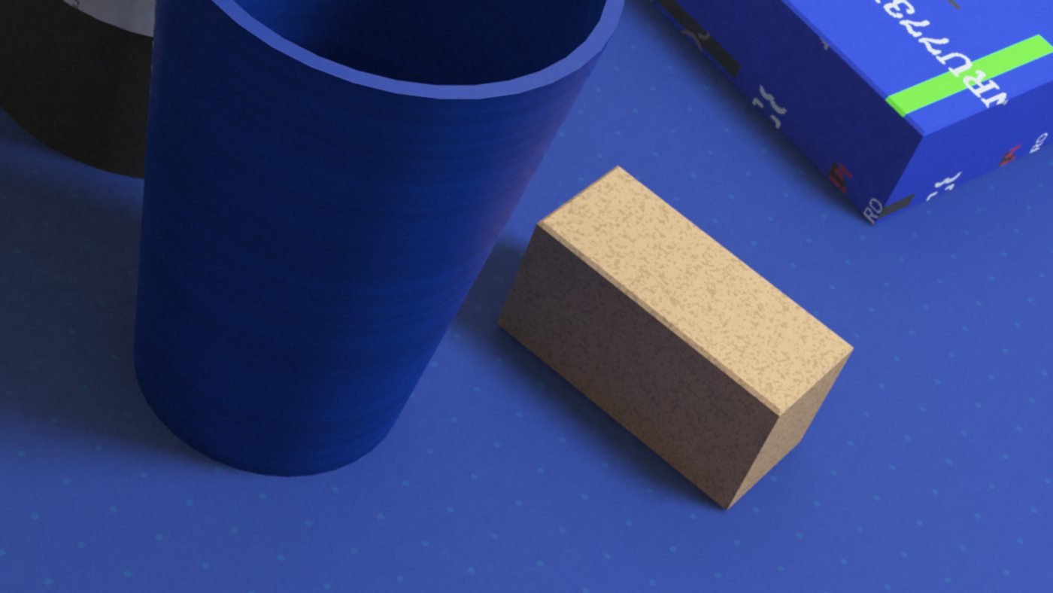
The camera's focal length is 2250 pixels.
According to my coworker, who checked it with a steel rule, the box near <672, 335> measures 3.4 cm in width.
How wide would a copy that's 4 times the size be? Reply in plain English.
Going by the figure you gave, it's 13.6 cm.
